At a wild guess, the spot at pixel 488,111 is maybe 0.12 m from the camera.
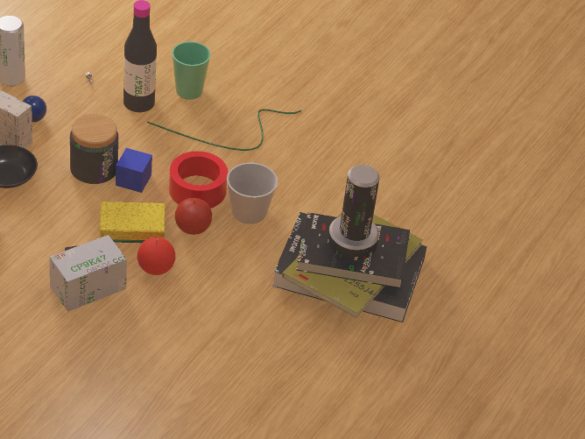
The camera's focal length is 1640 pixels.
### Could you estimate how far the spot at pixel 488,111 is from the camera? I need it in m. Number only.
3.2

